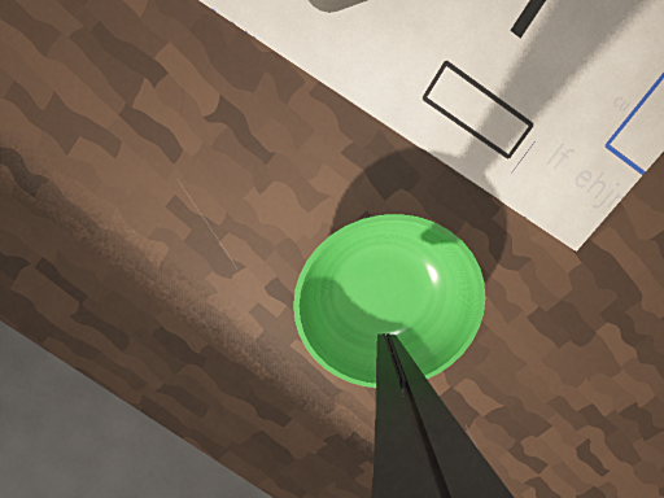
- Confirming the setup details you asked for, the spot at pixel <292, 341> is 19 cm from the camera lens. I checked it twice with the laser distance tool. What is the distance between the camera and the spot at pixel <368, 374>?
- 16.9 cm
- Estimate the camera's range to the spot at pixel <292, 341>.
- 19 cm
